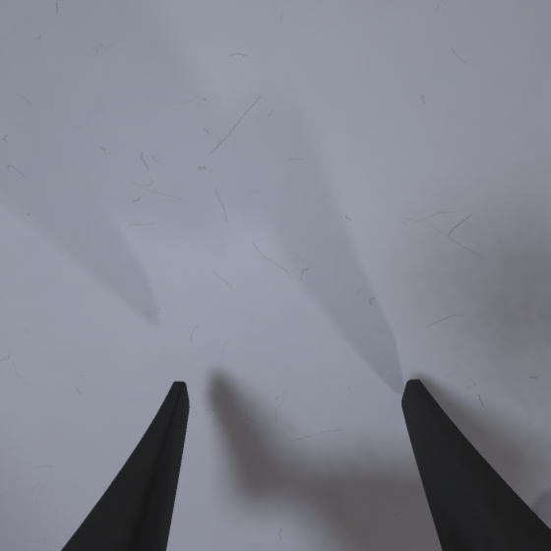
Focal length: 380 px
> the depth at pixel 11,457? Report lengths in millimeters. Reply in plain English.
Looks like 178 mm.
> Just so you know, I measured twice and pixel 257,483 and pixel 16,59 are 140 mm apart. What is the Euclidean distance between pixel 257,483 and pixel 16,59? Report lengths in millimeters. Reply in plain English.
140 mm
